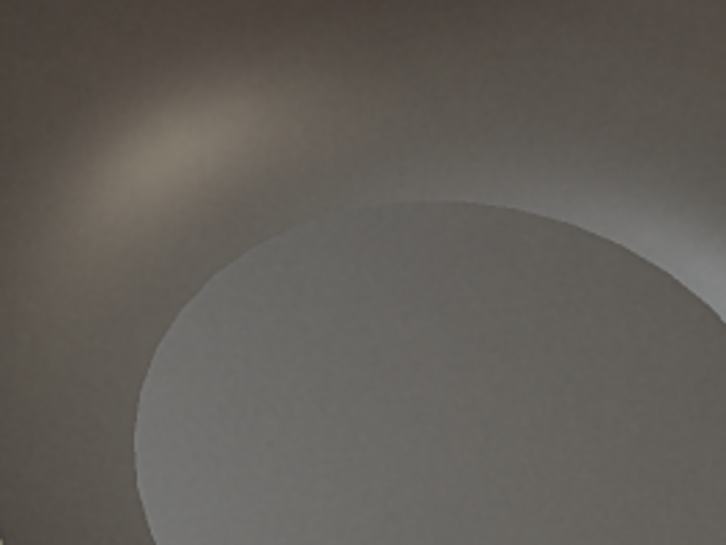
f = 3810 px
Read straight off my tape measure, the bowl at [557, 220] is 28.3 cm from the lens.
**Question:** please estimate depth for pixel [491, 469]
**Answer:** 26.8 cm

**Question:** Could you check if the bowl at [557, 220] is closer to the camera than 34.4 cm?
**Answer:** yes

